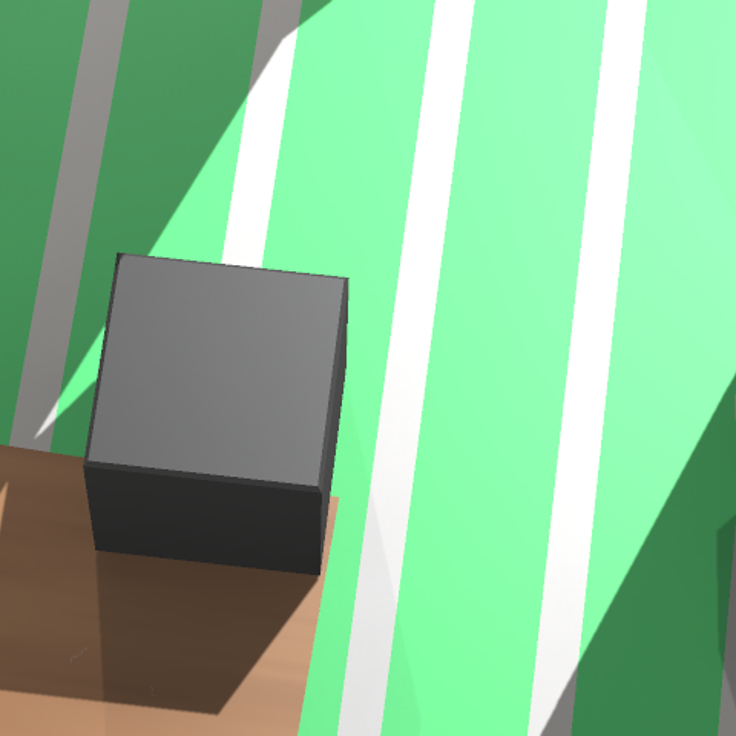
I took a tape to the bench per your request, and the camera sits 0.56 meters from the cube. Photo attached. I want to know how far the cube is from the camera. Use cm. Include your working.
Distance ≈ 56.0 cm (from the question)
There's nothing to calculate: the depth is 56.0 cm.
